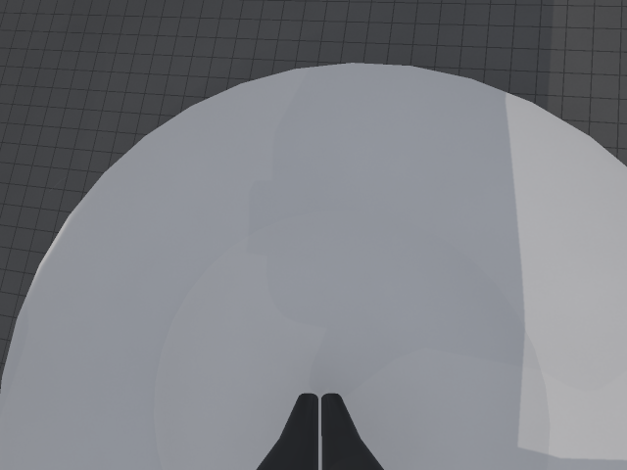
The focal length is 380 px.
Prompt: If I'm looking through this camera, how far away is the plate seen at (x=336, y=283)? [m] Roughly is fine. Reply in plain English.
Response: Depth: 0.14m.

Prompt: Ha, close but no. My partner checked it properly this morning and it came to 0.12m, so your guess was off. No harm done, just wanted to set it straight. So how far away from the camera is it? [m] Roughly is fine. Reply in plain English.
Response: I'll go with the given 0.12m.

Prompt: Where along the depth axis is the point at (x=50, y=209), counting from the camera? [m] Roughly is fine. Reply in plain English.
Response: The depth is 0.14m.

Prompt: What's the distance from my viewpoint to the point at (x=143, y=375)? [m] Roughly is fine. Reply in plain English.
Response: It's 0.12m away.

